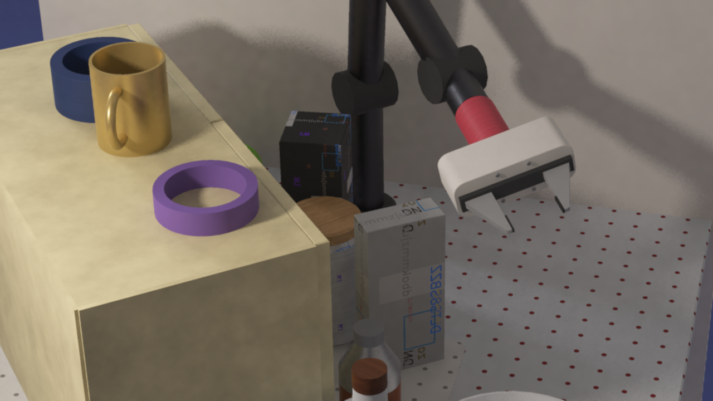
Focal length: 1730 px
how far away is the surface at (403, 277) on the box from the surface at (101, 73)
0.37 m.
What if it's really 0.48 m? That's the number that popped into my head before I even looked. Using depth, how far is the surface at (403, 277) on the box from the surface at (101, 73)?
0.37 m.
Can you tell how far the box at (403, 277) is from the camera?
1.76 m.
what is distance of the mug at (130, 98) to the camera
1.65 m.
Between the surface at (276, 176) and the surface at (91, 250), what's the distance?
0.66 m.
